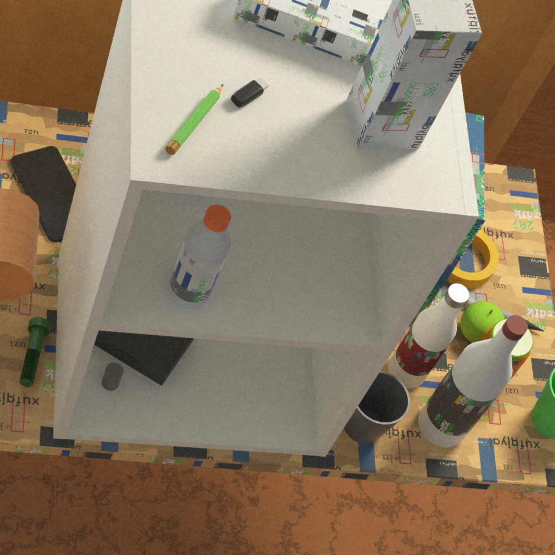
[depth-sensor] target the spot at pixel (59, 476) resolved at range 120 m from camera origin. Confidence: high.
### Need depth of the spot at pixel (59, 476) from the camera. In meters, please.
That 120 m doesn't fit this picture. I'd estimate 3.1 m.

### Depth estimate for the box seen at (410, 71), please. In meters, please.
It's roughly 1.67 m from the lens.

